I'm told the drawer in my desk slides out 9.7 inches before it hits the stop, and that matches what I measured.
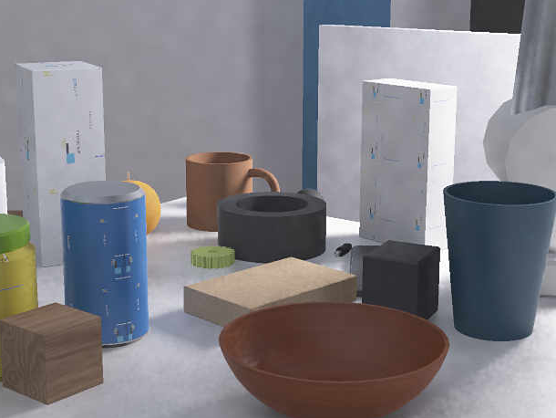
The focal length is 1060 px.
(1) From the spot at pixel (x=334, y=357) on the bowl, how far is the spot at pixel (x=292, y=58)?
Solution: 115.5 inches
